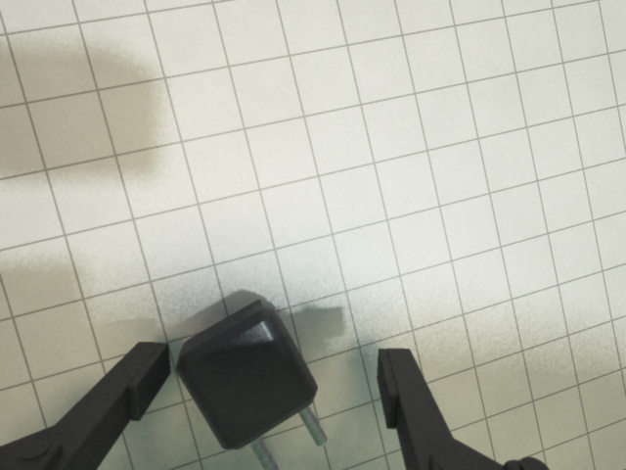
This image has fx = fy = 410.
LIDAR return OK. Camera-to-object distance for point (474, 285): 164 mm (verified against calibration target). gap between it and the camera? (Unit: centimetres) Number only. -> 16.4
